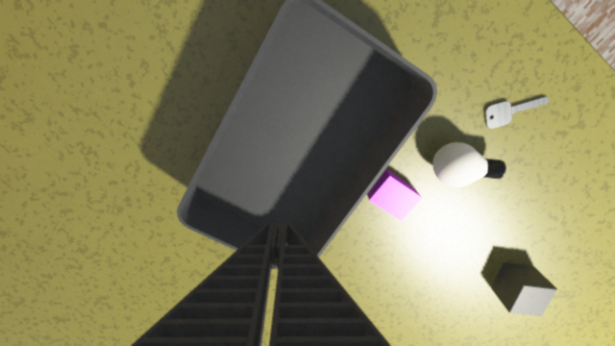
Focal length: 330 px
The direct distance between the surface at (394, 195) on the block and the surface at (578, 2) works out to 52 inches.
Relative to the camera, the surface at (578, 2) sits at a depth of 44 inches.
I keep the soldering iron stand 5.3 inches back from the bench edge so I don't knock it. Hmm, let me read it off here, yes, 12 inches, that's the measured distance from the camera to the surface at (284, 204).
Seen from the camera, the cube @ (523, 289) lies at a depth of 12 inches.
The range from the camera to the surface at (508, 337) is 15 inches.
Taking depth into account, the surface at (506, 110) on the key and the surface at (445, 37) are 3 inches apart.
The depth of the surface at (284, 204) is 12 inches.
